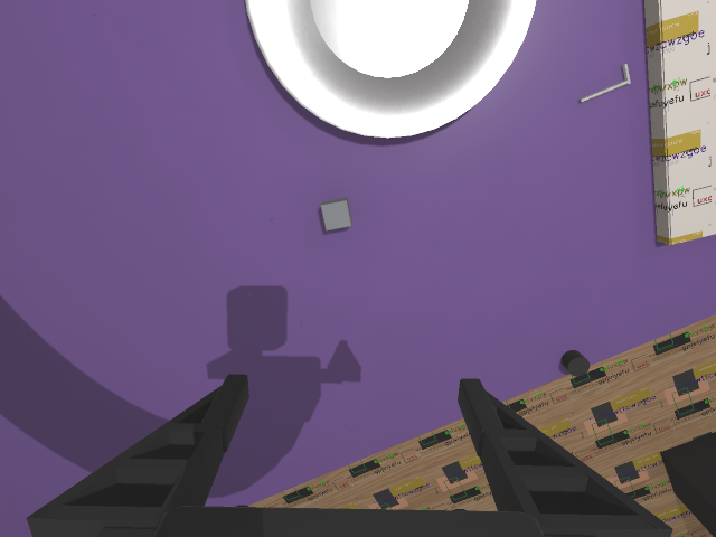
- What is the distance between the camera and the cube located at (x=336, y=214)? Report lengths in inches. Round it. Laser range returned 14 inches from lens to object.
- Using the given value, 14 inches.
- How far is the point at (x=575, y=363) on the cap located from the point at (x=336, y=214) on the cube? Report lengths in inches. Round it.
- Straight line: 11 inches.
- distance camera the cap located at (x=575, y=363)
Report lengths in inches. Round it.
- The depth is 16 inches.
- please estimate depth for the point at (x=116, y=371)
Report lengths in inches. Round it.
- It's 17 inches away.
